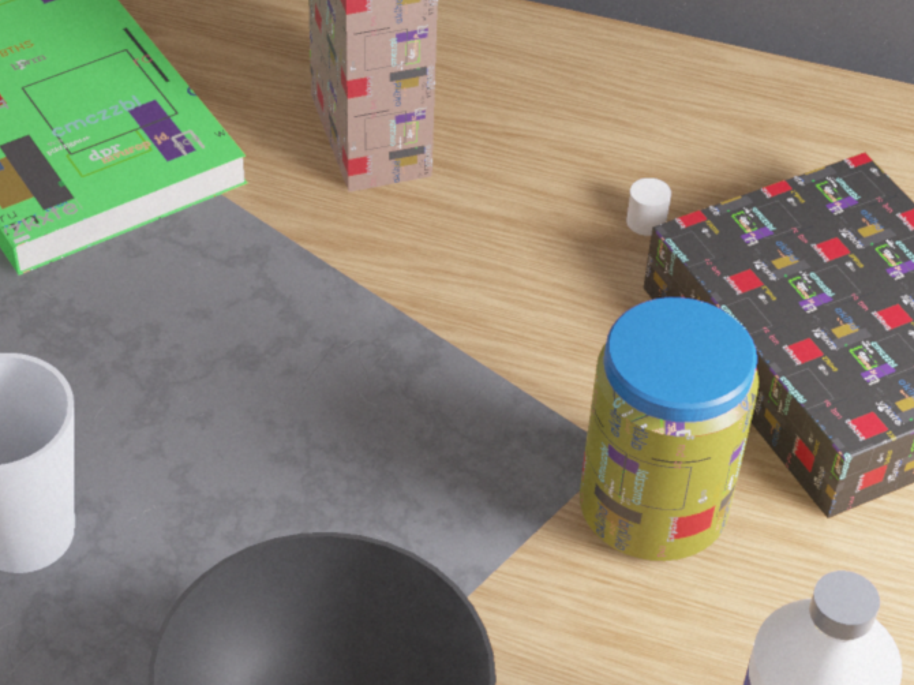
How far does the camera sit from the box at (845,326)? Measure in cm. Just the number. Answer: 114.7
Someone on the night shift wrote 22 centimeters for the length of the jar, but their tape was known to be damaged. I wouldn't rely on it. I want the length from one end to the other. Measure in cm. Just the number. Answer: 15.2
